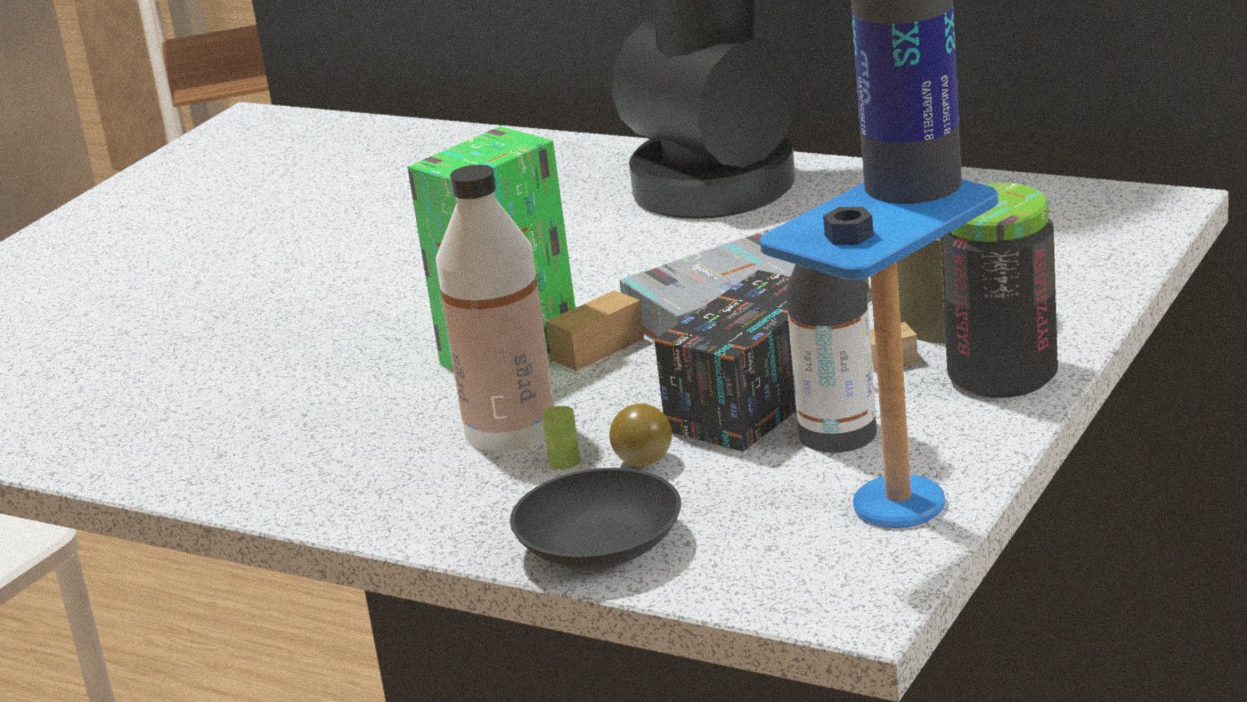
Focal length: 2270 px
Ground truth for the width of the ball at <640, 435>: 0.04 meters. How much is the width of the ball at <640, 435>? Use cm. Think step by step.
Physical size = 4.0 cm (your figure)
Answer: 4.0 cm
